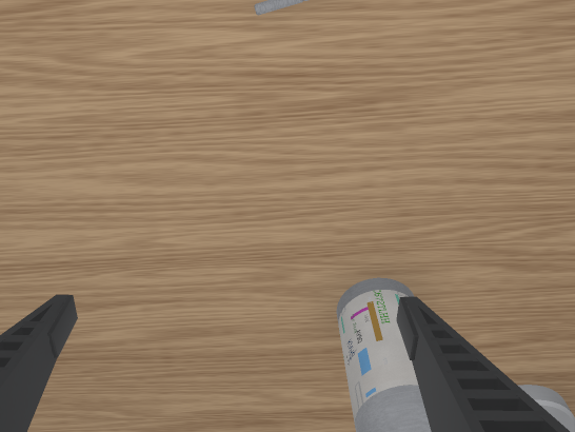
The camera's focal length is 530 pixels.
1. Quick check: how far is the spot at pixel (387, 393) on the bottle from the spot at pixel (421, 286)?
12.2 centimeters
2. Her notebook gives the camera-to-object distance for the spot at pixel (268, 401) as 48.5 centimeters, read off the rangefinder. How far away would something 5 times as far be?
242.5 centimeters
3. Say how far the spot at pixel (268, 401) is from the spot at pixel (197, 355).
8.4 centimeters
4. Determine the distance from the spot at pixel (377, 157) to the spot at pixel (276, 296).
14 centimeters
